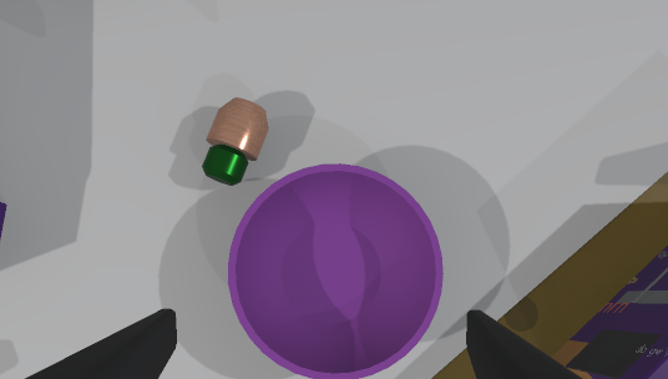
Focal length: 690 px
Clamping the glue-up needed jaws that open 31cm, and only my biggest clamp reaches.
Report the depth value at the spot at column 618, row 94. 32.8cm
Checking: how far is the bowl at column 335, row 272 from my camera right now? 29.8cm
